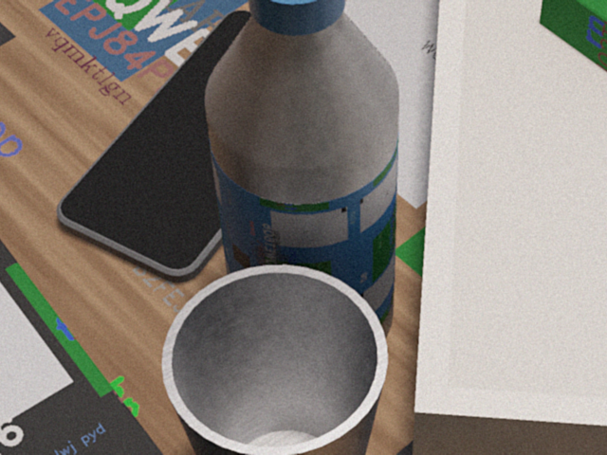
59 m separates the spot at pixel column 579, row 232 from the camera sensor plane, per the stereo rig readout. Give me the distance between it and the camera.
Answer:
About 59 cm, going by the photo. Is 59 m a typo?
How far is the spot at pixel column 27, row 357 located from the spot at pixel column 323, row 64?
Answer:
14 cm
